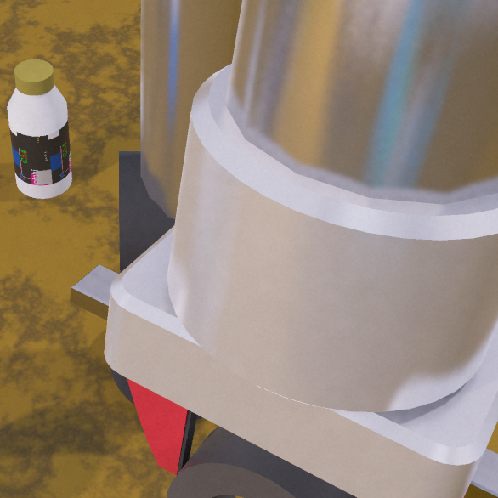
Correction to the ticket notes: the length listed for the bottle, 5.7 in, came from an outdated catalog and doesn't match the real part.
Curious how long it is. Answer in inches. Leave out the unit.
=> 4.7
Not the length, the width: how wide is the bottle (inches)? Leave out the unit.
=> 1.8
